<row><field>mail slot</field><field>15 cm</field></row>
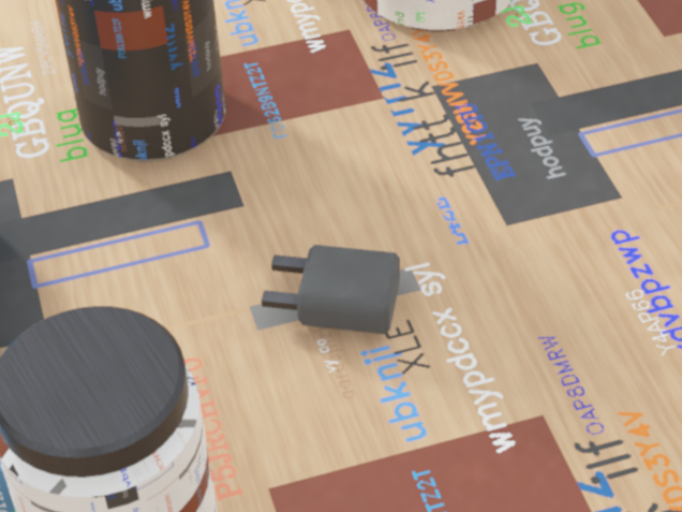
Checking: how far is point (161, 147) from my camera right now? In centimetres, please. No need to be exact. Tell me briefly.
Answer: 74 cm or so.
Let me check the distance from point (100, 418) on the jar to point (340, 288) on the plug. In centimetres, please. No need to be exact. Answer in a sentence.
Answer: It comes to 18 cm.
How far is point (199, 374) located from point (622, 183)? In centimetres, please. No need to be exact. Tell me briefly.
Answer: approx 23 cm
